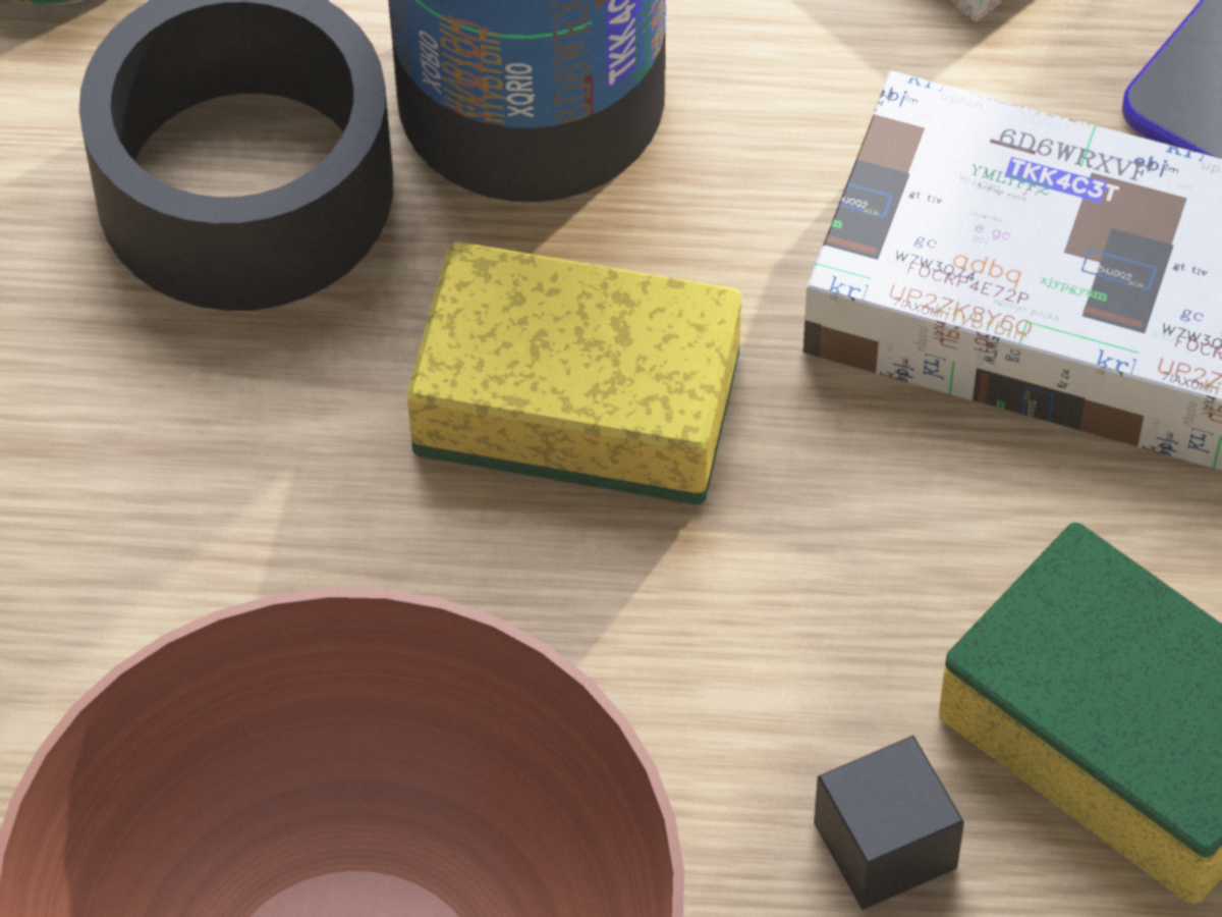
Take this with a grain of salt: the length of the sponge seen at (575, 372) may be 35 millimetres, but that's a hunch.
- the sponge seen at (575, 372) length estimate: 95 millimetres
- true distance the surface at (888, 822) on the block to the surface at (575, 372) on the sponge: 175 millimetres
